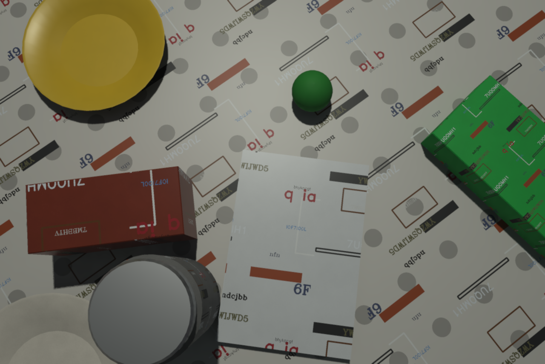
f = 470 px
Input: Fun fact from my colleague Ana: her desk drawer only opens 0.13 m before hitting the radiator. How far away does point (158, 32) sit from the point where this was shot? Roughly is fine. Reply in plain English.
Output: Point (158, 32) is at a depth of 0.51 m.
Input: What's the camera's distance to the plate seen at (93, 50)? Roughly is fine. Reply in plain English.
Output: Measured from the camera, the plate seen at (93, 50) is 0.52 m away.
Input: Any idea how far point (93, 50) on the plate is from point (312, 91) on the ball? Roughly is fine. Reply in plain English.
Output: The straight-line distance between point (93, 50) on the plate and point (312, 91) on the ball is 0.25 m.
